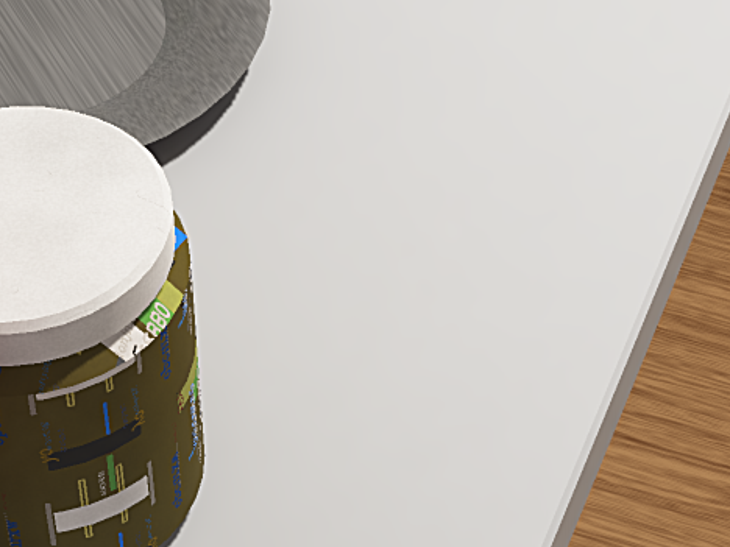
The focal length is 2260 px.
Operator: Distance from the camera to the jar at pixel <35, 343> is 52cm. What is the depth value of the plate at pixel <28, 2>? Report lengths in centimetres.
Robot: roughly 74.9cm
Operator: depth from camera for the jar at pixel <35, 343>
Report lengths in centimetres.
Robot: 52cm
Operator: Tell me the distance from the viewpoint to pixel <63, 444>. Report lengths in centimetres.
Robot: roughly 54.3cm
